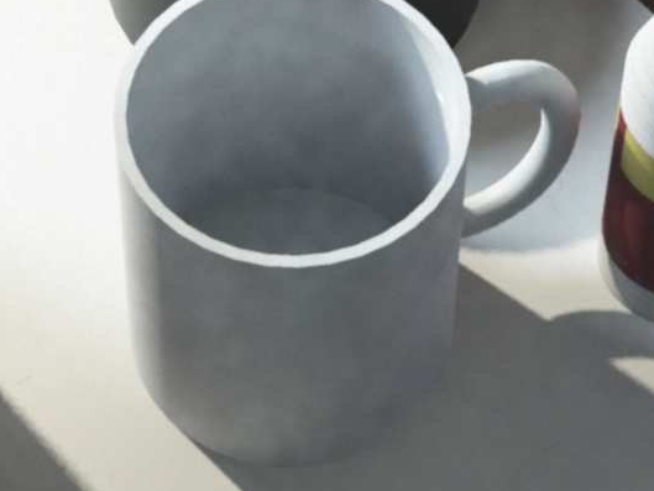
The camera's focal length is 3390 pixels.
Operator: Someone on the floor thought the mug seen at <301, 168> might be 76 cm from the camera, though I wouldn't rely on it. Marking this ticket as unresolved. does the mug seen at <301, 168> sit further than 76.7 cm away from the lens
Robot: yes
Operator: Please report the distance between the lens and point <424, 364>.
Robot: 87.2 cm
